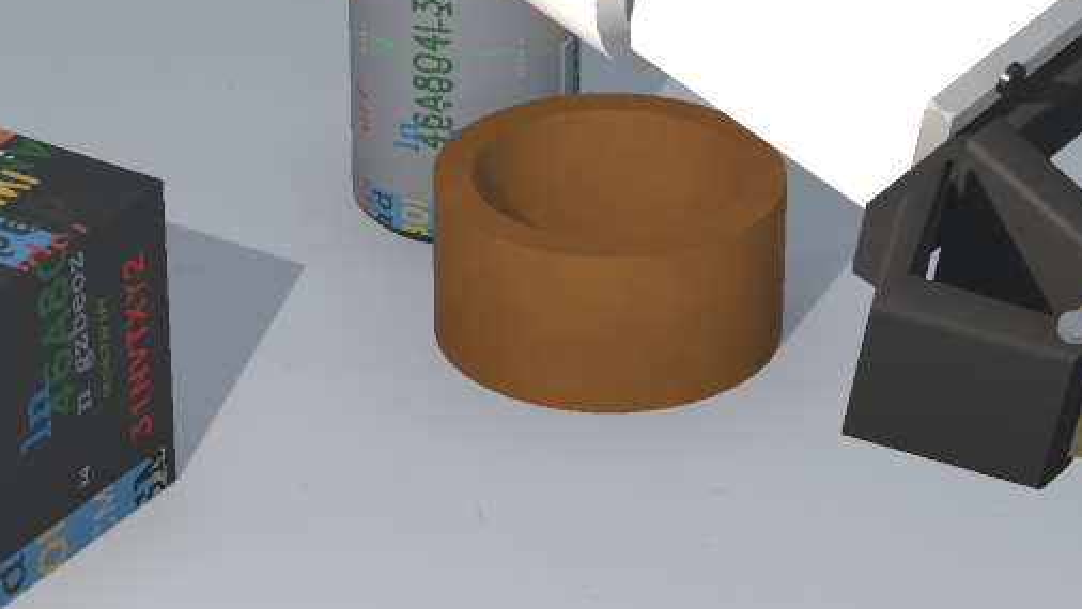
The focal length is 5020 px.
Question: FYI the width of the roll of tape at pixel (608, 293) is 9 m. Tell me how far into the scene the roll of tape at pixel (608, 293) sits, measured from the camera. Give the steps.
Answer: 9 m can't be right, so I'll go by the picture.
Actual span ≈ 9.5 cm
Endpoints: (435, 252), (783, 252)
Span in the image = 783 − 435 = 348 px
Distance from the camera = focal length × actual span ÷ span in the image = 5020 × 9.5 ÷ 348 = 137.0 cm
